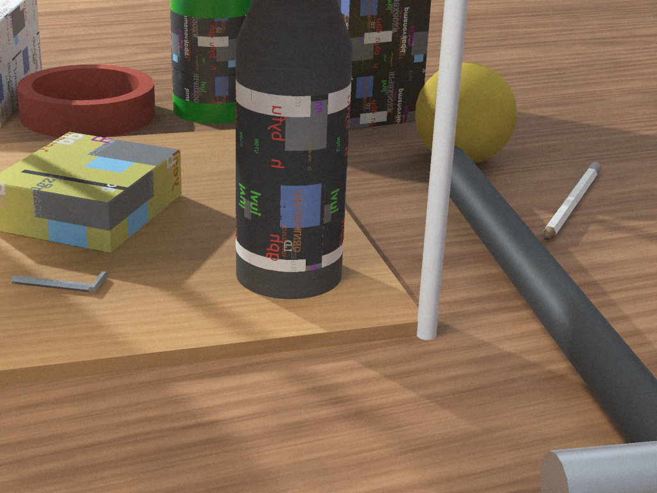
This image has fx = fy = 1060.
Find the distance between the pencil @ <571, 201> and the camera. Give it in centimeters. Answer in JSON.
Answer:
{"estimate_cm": 63.8}
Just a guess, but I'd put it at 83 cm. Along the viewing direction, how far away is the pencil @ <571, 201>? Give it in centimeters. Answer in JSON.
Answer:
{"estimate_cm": 63.8}
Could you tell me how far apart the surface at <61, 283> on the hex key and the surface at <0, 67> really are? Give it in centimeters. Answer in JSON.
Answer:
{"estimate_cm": 27.9}
